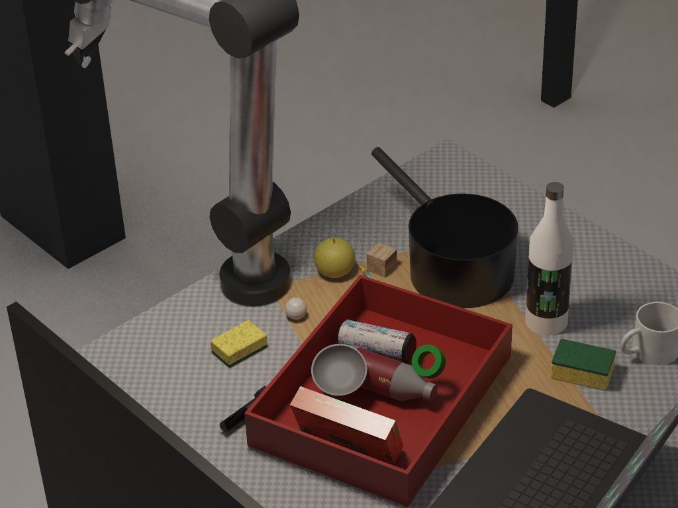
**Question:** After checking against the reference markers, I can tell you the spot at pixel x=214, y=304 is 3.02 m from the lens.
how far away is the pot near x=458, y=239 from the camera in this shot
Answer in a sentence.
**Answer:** Along the camera's viewing axis, the pot near x=458, y=239 is 3.13 m out.

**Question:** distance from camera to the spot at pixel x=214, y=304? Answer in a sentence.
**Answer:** The camera depth at the spot at pixel x=214, y=304 is 3.02 m.

